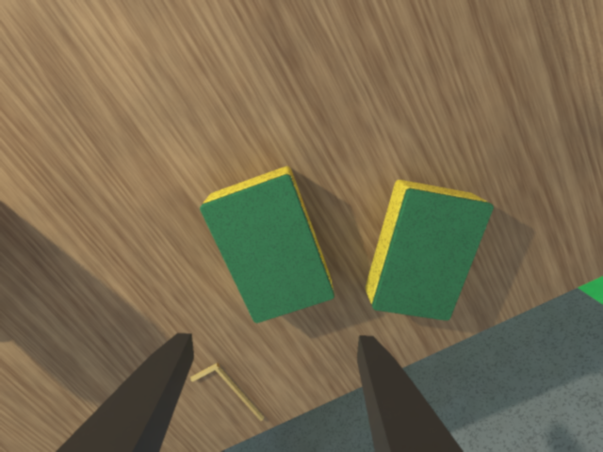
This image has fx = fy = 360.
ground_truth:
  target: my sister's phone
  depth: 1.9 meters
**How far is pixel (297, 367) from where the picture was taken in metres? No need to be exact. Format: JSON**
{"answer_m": 0.32}

